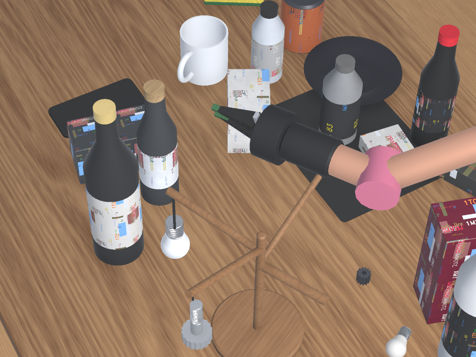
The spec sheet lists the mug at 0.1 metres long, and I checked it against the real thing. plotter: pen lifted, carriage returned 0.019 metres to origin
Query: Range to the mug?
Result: Approximately 1.7 metres
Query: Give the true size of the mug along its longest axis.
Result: 0.1 metres
